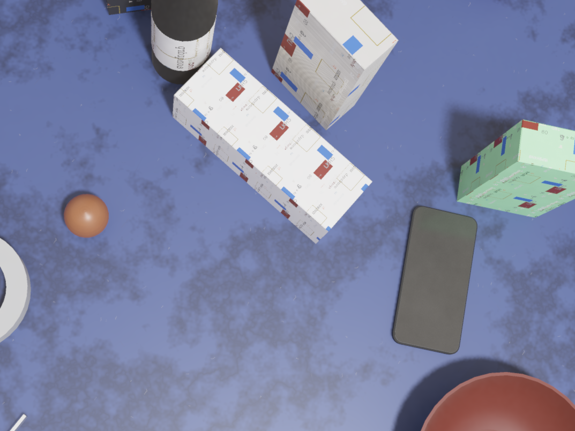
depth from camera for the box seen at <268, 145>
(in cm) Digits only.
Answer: 85.6
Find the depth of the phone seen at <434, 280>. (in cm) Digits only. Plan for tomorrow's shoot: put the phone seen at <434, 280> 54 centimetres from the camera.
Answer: 91.7
